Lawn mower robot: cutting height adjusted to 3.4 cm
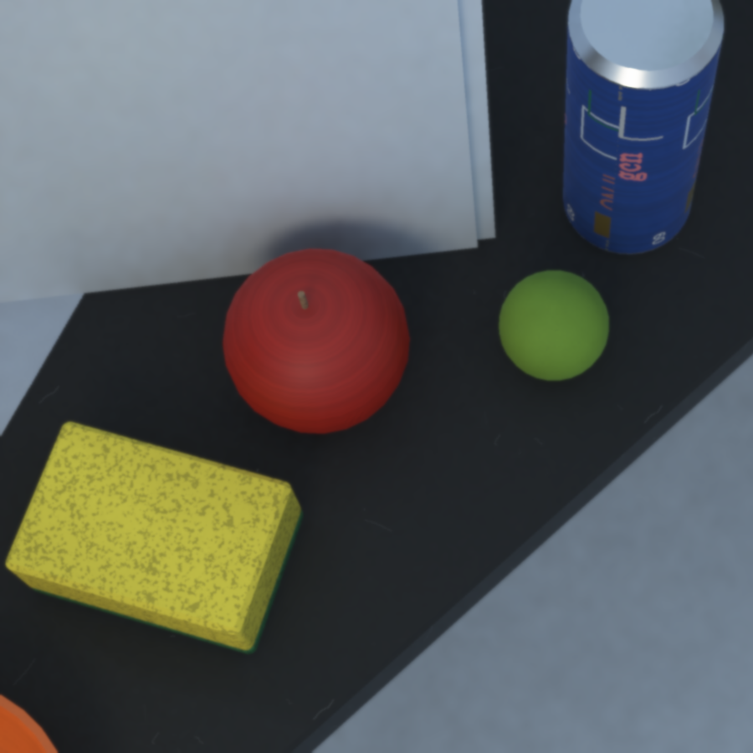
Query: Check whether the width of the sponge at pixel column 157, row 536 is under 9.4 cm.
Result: Yes
